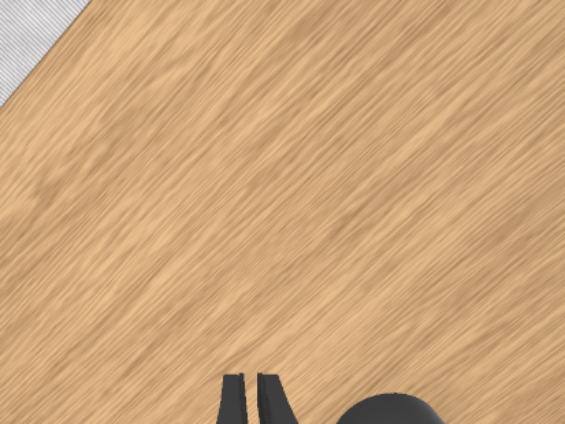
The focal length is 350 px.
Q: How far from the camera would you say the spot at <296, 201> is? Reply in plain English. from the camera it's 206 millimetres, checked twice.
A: You said it's 206 millimetres.
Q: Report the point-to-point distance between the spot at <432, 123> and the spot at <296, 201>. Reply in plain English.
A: I get 85 millimetres.
